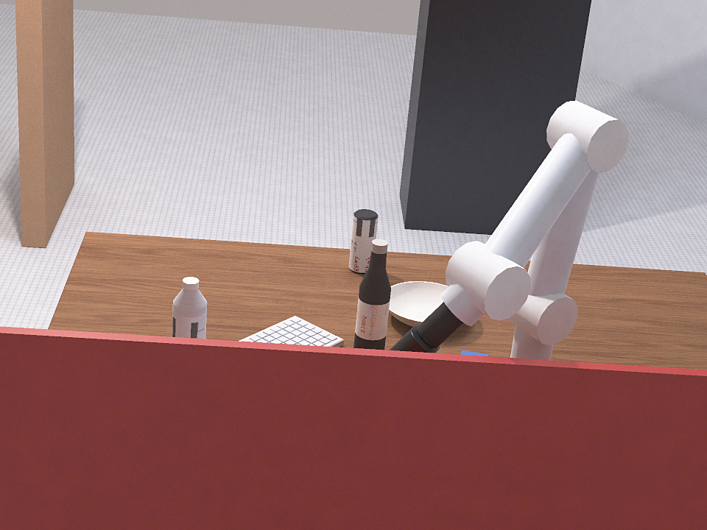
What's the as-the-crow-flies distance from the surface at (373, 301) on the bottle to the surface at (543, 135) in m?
Roughly 2.18 metres.
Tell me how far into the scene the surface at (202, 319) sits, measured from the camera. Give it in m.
Roughly 2.4 metres.
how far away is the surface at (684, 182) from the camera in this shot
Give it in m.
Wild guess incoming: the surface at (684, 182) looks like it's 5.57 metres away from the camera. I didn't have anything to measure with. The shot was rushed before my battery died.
Roughly 5.26 metres.
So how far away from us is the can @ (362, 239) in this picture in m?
Roughly 2.78 metres.
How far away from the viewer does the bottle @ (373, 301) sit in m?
Roughly 2.43 metres.
